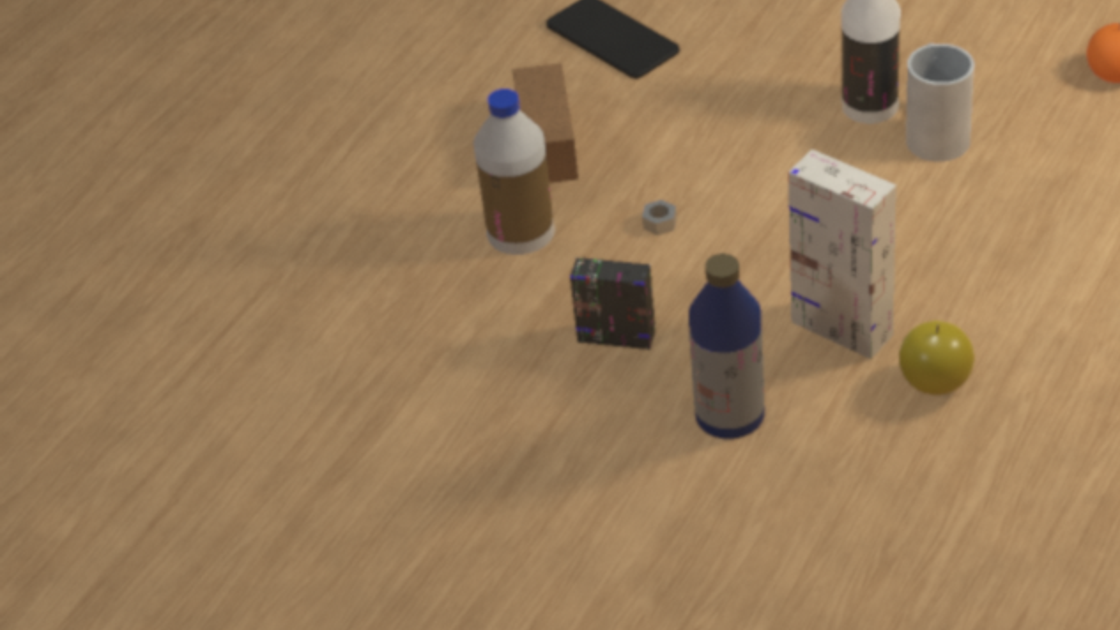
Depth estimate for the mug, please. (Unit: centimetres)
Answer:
Measured from the camera, the mug is 230 cm away.
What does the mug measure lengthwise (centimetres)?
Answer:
The overall length of the mug works out to 12 cm.
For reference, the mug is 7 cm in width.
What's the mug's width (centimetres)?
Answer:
For the mug, the width is 7 cm.
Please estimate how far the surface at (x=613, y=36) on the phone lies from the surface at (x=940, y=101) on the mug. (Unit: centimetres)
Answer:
Between the surface at (x=613, y=36) on the phone and the surface at (x=940, y=101) on the mug, the distance is 45 cm.
